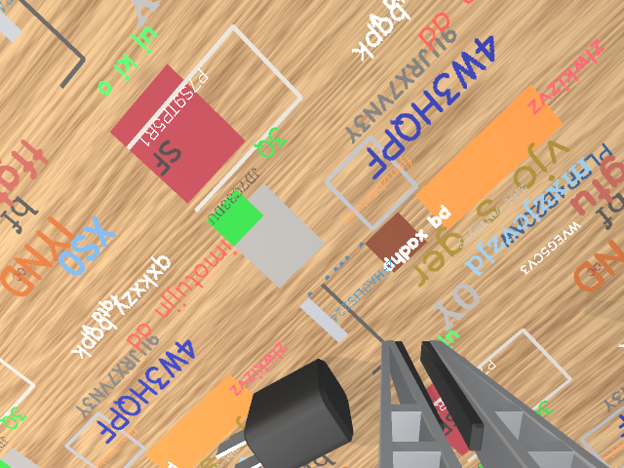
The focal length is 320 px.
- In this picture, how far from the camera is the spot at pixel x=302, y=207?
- The camera is separated from the spot at pixel x=302, y=207 by 14.3 cm.
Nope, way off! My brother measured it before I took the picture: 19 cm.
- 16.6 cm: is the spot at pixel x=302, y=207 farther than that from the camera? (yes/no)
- Yes
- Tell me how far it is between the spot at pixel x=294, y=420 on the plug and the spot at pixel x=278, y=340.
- The spot at pixel x=294, y=420 on the plug and the spot at pixel x=278, y=340 are 4.8 cm apart.
